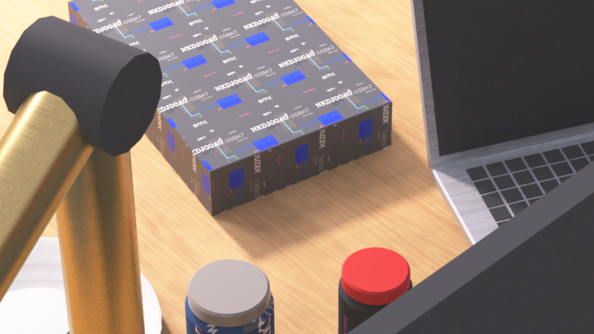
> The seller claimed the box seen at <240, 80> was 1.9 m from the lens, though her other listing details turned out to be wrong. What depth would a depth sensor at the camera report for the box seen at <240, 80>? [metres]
Approximately 1.98 m
